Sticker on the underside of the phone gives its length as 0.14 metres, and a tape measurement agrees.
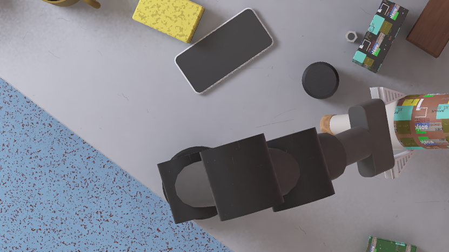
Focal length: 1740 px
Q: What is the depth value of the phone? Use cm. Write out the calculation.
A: True span = 14.0 cm (from the question)
Opposite edges: (184, 77), (262, 24)
Span in the image = √((262 - 184)² + (77 - 24)²) = 94 px
Distance from the camera = focal length · true span / span in the image = 1740 · 14.0 / 94 = 259.1 cm
